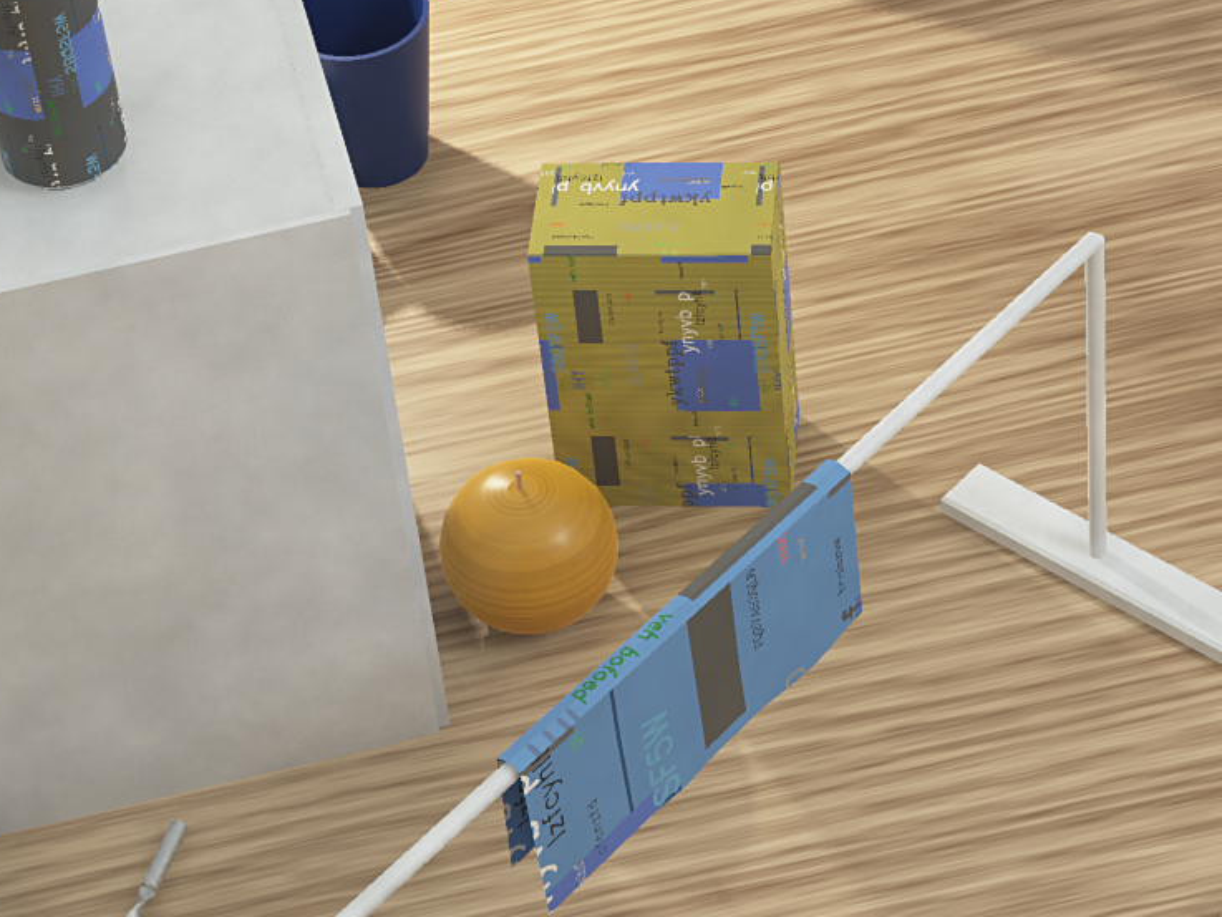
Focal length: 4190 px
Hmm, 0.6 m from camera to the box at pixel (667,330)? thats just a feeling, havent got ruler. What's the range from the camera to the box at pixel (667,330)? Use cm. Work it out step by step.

True size ≈ 11.8 cm
Edges: (538, 334), (791, 334)
Size in pixels = 791 - 538 = 253 px
Depth = focal length · true size / size in pixels = 4190 · 11.8 / 253 = 195.4 cm
